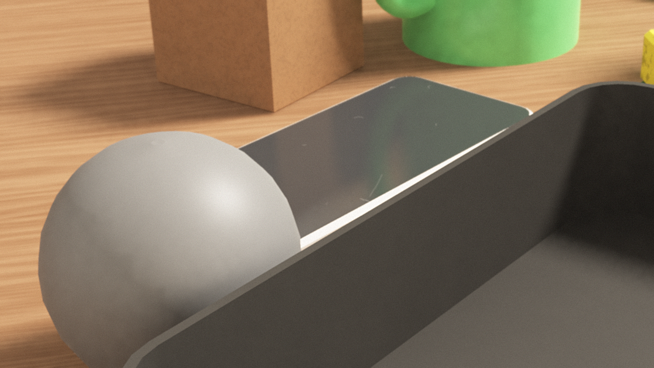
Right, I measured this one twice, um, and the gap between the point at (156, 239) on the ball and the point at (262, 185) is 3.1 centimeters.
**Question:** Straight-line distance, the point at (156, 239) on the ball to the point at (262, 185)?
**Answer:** 3.1 centimeters

